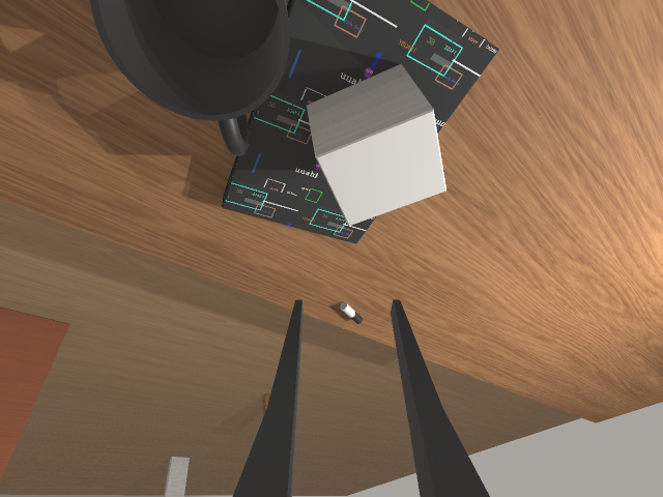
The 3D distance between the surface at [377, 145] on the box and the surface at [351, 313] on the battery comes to 29 cm.
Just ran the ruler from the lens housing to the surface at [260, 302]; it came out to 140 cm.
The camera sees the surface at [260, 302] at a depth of 140 cm.
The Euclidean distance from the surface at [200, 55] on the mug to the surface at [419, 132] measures 13 cm.
